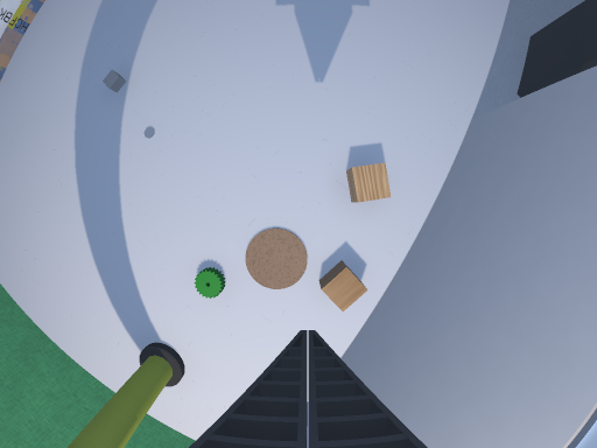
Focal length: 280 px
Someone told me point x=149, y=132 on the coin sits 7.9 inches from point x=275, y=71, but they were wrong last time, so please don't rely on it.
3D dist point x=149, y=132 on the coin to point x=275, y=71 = 9.1 inches.
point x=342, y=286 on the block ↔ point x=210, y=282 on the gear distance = 7.8 inches.
